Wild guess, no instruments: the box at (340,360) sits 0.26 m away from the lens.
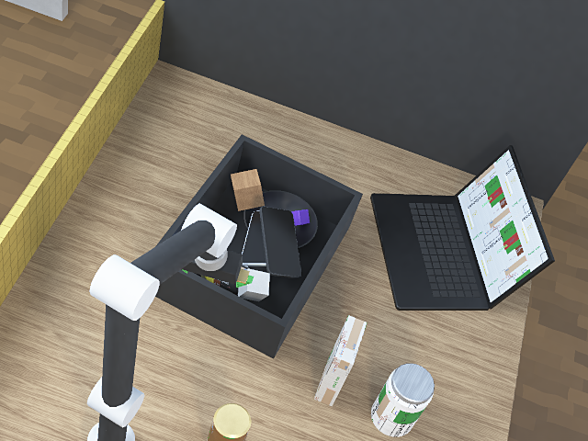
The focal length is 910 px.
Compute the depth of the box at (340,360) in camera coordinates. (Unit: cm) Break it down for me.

True size ≈ 4.3 cm
Edge pixels: (330, 356), (352, 366)
Size in the image = √((352 − 330)² + (366 − 356)²) = 24 px
Distance = focal length × true size / size in the image = 910 × 4.3 / 24 = 163.0 cm
